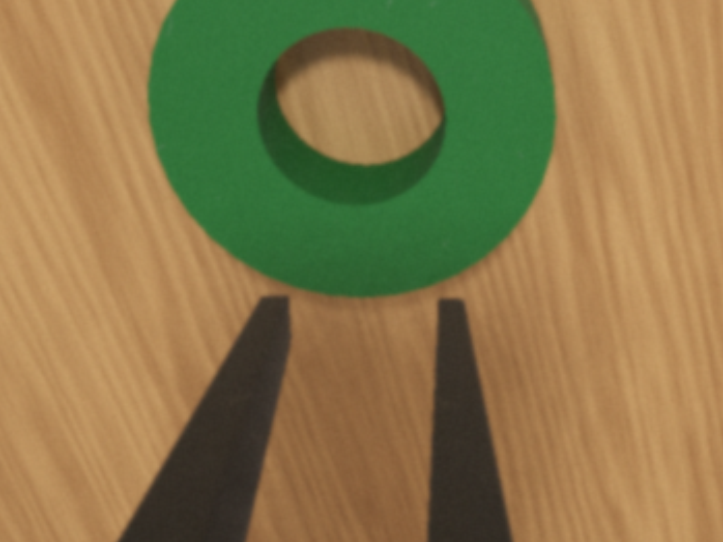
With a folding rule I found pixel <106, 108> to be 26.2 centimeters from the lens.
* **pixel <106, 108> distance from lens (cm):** 26.2
